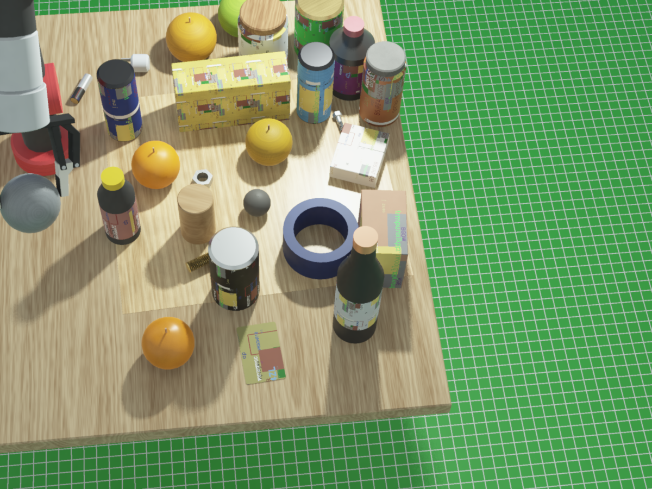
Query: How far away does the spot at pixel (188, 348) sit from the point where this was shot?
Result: ~1.57 m.
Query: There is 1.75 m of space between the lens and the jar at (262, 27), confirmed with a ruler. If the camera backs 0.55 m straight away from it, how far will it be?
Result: 2.3 m.
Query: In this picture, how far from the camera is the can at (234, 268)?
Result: ~1.55 m.
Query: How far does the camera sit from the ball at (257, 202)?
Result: ~1.7 m.
